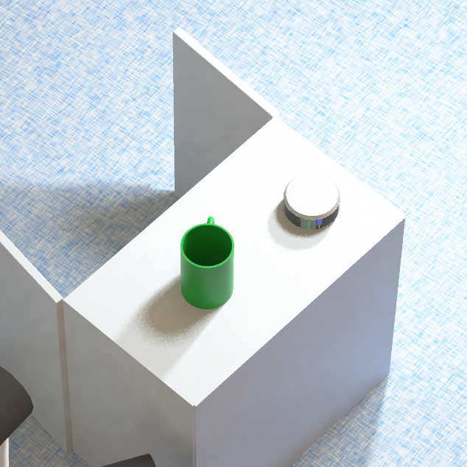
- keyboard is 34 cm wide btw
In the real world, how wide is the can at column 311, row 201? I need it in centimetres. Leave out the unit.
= 8
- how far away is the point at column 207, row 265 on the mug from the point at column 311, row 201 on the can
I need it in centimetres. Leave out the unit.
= 18
